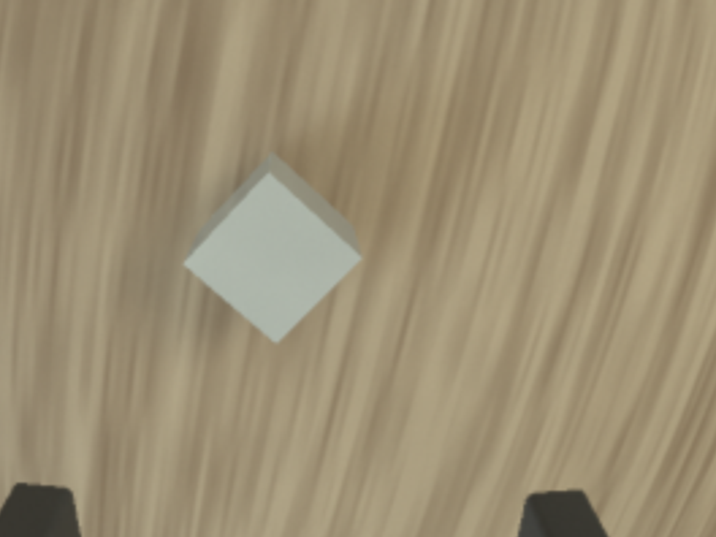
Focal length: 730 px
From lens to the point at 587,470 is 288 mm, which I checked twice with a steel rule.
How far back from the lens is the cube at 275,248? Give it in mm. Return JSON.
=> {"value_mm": 209}
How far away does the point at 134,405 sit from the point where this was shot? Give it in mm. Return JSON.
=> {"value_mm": 262}
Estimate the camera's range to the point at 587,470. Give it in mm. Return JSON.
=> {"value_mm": 288}
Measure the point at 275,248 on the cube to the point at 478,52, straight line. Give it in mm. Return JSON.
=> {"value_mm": 94}
